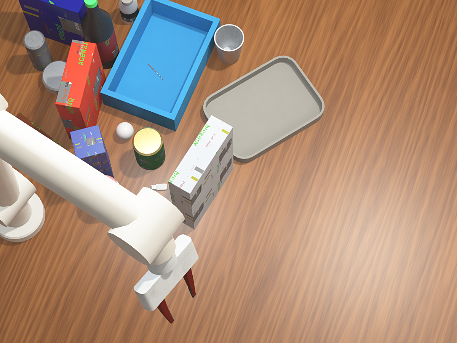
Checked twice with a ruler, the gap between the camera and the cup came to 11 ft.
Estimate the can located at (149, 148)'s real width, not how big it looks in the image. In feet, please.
0.3
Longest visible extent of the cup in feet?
0.4
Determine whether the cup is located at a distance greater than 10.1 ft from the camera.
yes
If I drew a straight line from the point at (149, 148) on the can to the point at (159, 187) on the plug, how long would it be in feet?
0.5
